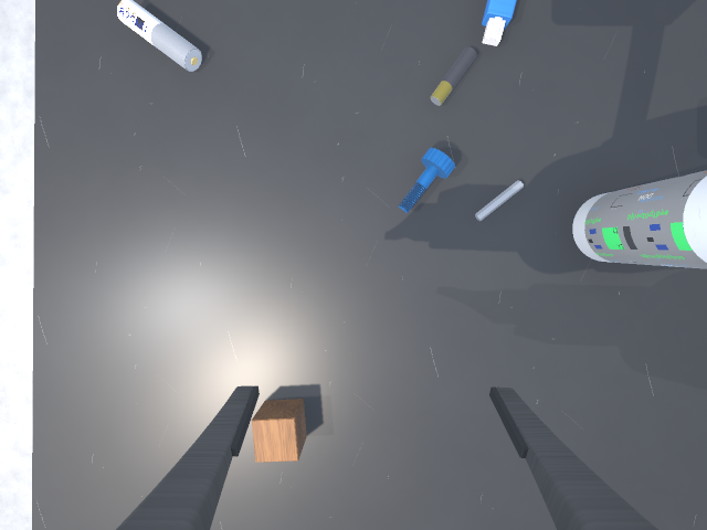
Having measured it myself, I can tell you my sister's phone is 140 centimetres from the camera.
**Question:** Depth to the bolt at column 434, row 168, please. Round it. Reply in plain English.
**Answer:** Relative to the camera, the bolt at column 434, row 168 sits at a depth of 25 centimetres.

